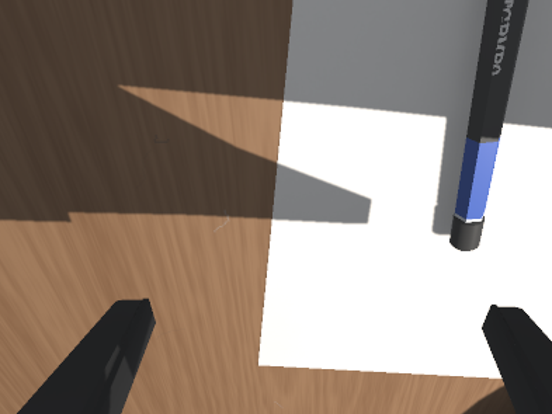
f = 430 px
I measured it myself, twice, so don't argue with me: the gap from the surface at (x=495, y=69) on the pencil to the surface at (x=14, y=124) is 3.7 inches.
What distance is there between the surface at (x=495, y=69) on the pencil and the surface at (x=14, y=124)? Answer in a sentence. No need to estimate: it's 3.7 inches.
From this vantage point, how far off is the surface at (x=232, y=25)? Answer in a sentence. The camera is 3.2 inches from the surface at (x=232, y=25).
